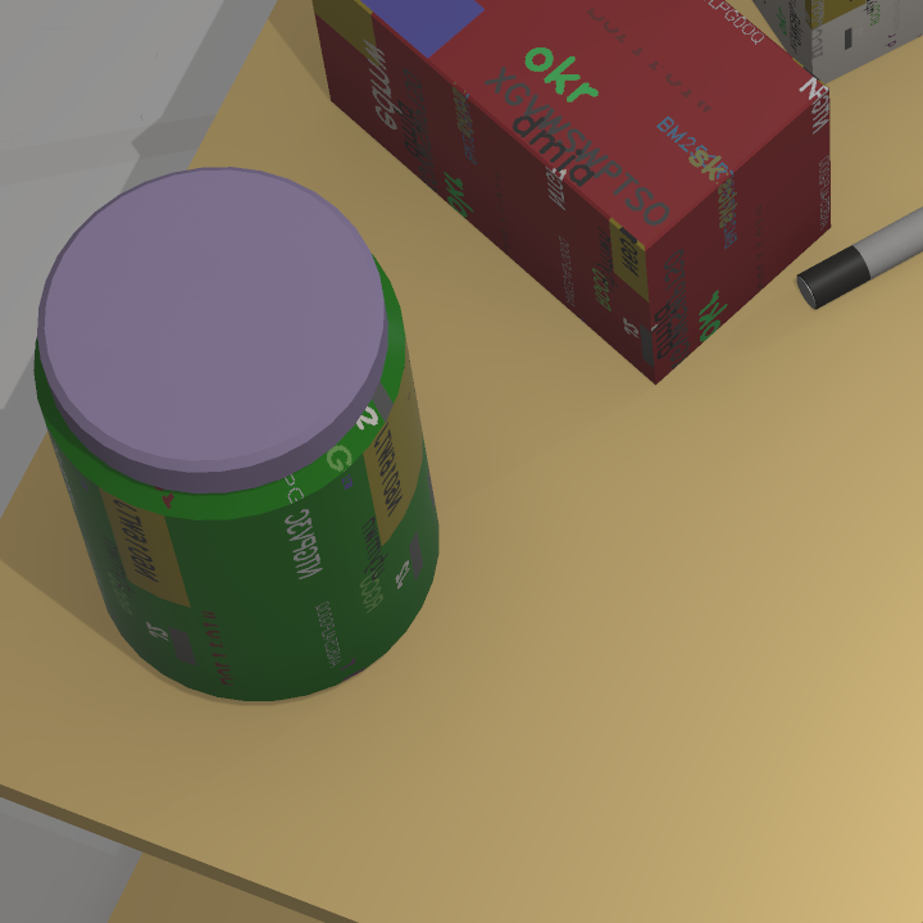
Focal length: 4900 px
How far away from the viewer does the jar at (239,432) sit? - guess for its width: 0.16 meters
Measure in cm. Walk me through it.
Physical size: about 8.6 cm
Edges: (59, 465), (417, 402)
Size in the image = sqrt((417 - 59)^2 + (465 - 402)^2) = 364 px
Depth = focal length * physical size / size in the image = 4900 * 8.6 / 364 = 115.8 cm
